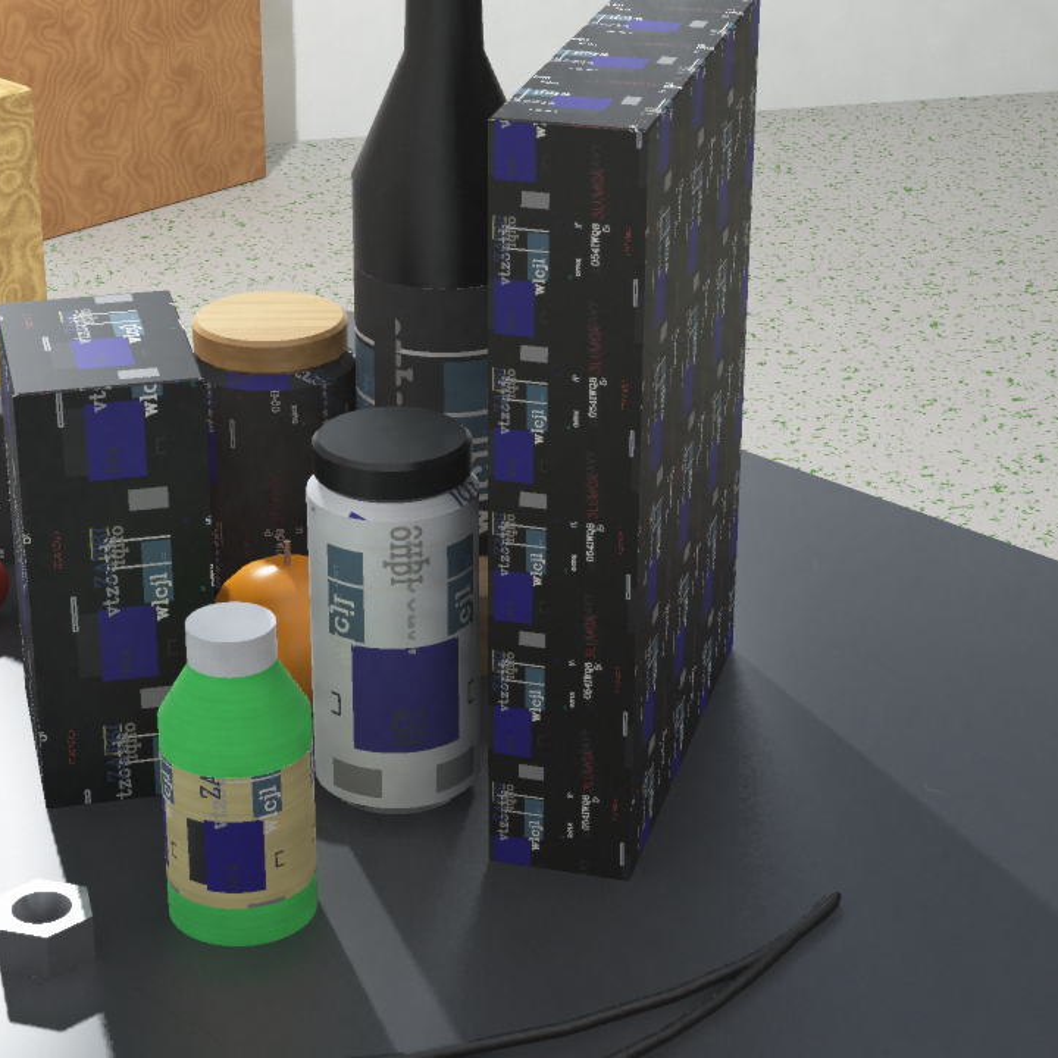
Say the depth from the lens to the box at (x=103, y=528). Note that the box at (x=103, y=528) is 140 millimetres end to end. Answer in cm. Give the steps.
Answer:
Physical size = 14.0 cm (your figure)
Edges: (94, 295), (135, 796)
Size in the image = √((135 − 94)² + (796 − 295)²) = 503 px
Focal length ≈ 2670 px
Distance = focal length × physical size ÷ size in the image = 2670 × 14.0 ÷ 503 = 74.3 cm
